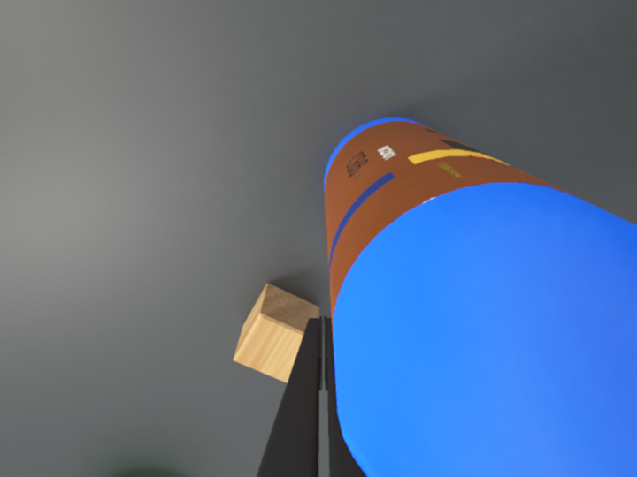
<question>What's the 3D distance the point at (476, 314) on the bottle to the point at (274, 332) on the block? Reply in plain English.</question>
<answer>Just about 161 mm.</answer>
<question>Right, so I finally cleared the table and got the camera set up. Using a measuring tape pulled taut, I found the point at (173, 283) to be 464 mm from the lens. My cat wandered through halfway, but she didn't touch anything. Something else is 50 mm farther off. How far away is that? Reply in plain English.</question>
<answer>That would be 514 mm.</answer>
